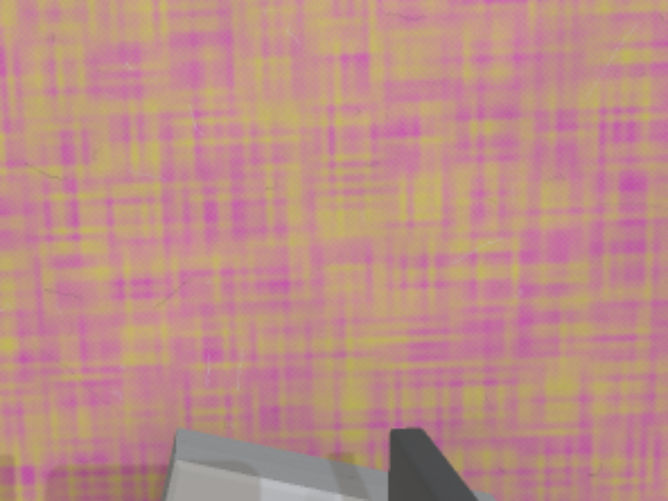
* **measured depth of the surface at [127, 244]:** 20.9cm
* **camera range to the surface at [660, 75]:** 22cm
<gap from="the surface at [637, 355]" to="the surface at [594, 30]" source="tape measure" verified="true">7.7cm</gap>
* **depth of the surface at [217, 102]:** 20.5cm
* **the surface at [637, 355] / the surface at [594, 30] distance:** 7.7cm
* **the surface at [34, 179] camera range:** 20.2cm
